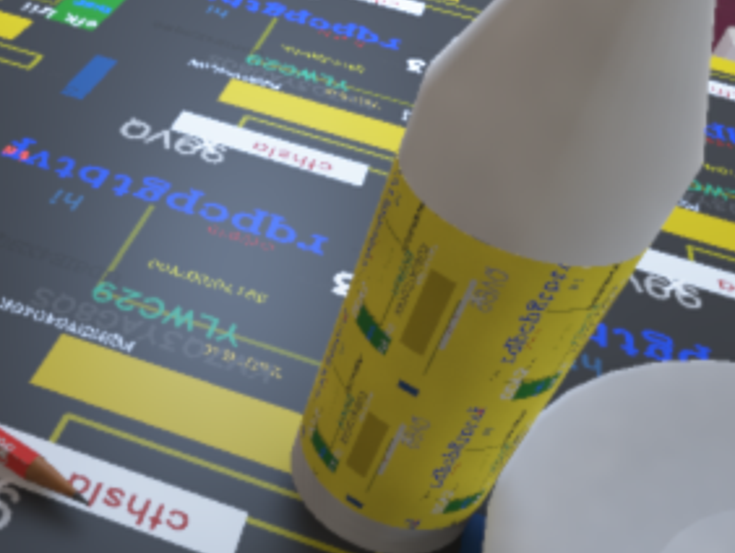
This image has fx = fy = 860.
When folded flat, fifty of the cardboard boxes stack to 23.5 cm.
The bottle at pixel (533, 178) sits 19.3 cm from the camera.
